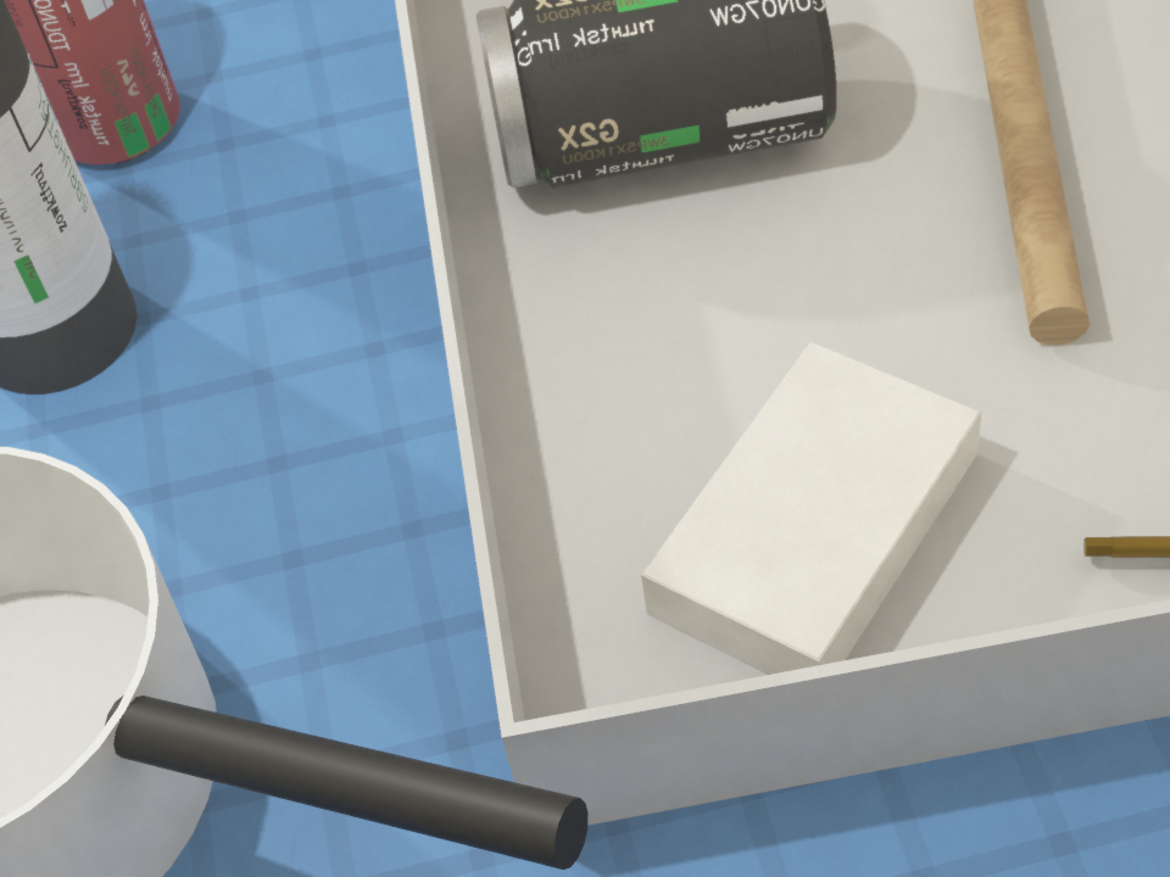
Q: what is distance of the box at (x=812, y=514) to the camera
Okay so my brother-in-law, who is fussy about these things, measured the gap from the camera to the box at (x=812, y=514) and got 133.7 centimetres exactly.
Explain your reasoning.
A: Depth = 133.7 cm, as given
So the depth is 133.7 cm.
